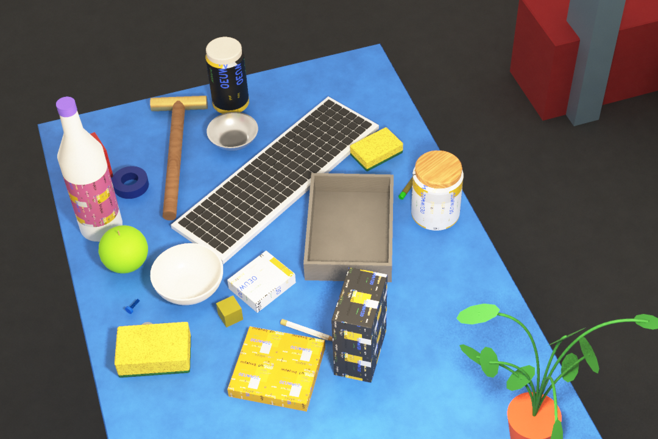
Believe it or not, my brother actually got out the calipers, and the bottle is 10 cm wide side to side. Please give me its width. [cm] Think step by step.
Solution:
Real size = 10.0 cm (from the question)
No estimate is needed, so the answer is 10.0 cm.
